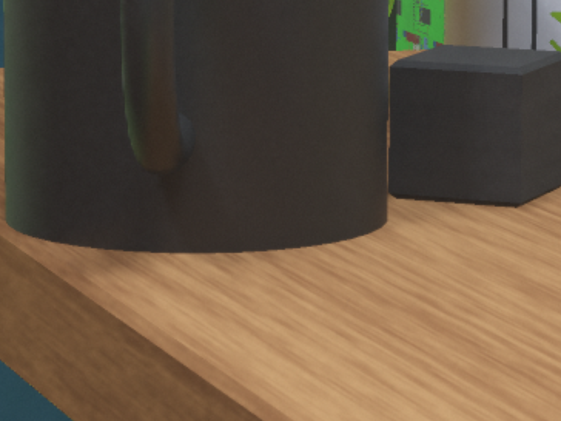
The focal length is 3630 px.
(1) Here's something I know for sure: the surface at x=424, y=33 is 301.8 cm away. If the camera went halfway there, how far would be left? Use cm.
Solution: Going by the figure you gave, it's 150.9 cm.
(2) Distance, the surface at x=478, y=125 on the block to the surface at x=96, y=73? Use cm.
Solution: It comes to 8.1 cm.
